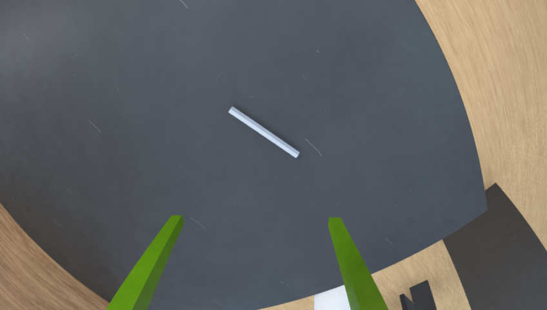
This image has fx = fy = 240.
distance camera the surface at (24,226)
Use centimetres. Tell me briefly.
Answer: I'd say 47.4 cm.
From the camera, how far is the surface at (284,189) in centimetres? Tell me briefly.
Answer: Estimated at 26.1 cm.
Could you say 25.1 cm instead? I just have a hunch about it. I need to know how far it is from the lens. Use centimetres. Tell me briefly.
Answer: Approximately 26.1 cm.
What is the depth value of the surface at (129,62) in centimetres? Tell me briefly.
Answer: Depth: 20 cm.
